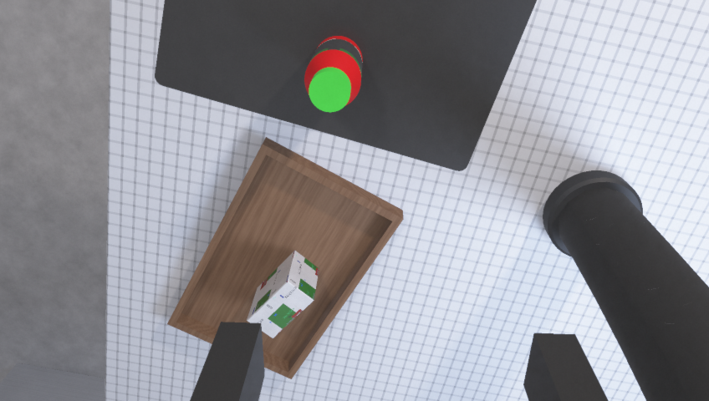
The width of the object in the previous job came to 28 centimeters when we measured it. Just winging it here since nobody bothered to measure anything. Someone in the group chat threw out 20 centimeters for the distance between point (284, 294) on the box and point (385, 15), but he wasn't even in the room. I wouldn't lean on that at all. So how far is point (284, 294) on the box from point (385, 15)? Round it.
Straight line: 27 centimeters.

